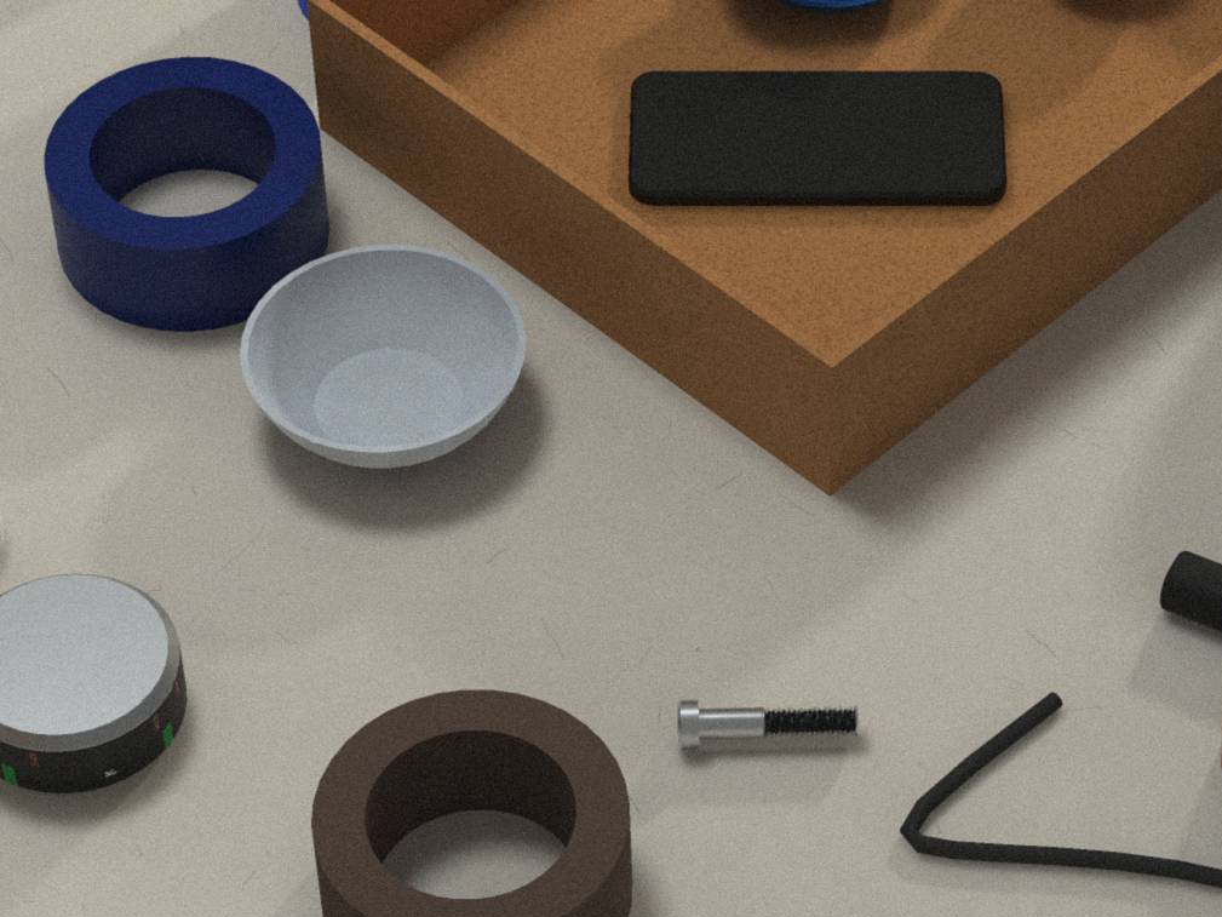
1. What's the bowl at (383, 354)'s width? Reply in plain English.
It's about 0.11 m across.
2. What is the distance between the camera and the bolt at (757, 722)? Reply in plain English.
Somewhere near 1.66 m.
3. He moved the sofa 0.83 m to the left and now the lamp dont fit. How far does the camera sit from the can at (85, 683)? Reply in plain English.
Looks like 1.64 m.
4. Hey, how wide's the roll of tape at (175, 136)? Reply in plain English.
Looks like 0.11 m.
